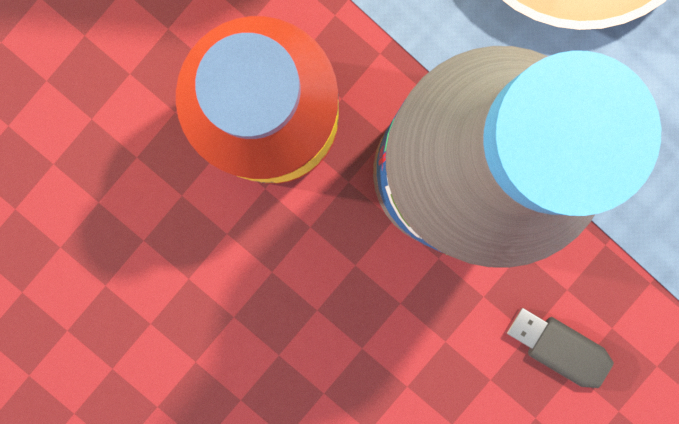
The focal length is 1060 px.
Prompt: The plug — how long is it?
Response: It measures roughly 4.3 cm.

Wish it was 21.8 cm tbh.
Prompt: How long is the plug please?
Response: Around 4.3 cm, longest side.

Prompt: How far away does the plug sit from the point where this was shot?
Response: 41.5 cm from the camera.

